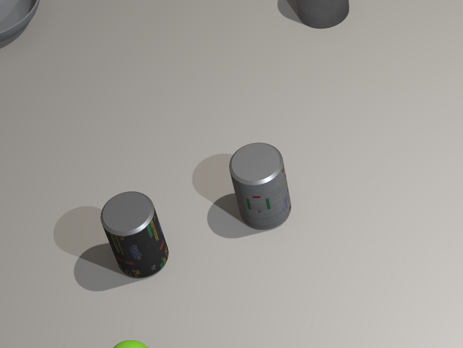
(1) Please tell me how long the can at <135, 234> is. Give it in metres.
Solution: 0.13 metres.
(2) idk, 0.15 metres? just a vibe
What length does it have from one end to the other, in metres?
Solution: 0.13 metres.
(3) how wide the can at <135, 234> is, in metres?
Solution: 0.07 metres.
